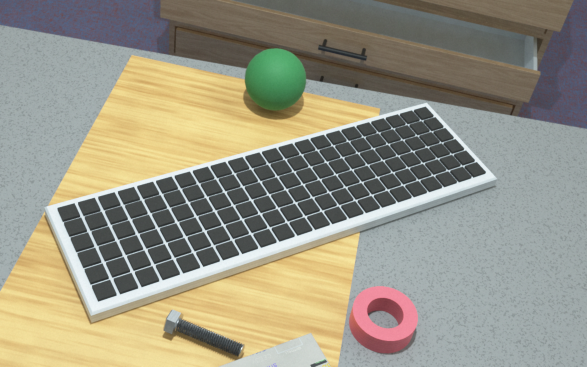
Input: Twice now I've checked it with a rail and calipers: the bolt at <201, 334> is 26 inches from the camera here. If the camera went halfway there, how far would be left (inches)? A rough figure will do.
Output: 13
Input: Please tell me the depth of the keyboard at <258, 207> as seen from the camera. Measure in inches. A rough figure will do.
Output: 30
